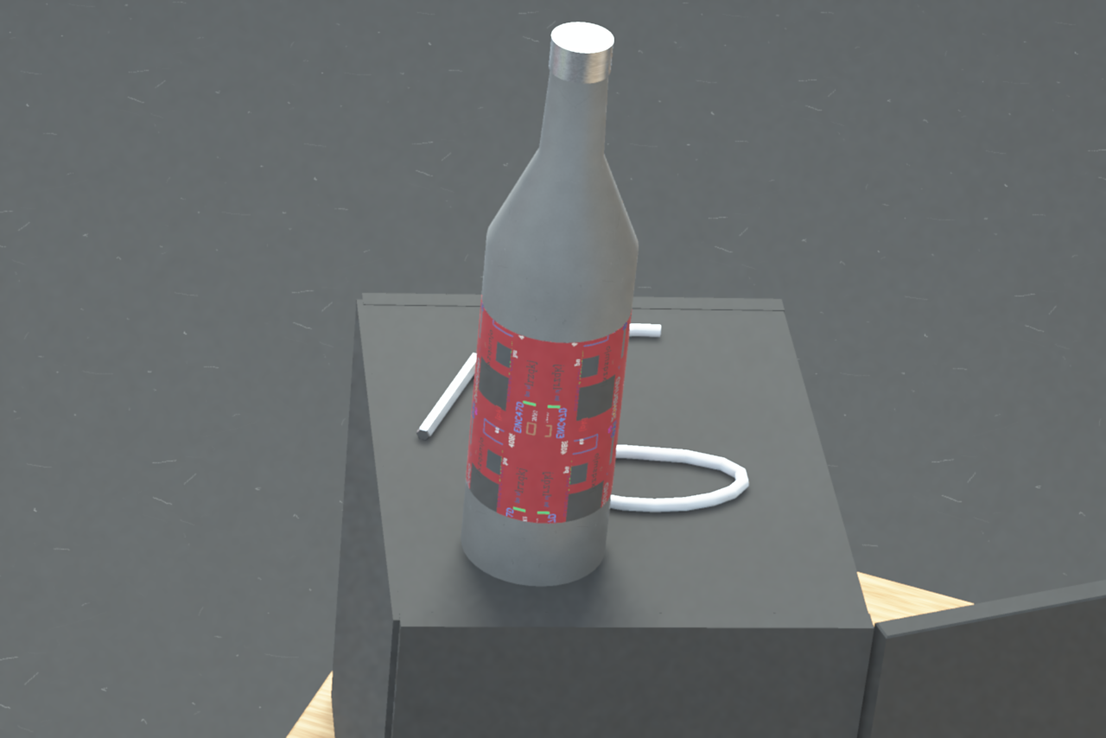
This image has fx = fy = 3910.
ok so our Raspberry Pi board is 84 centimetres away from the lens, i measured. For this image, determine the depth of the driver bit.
214 centimetres
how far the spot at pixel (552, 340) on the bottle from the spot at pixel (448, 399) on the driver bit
22 centimetres
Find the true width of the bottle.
7 centimetres
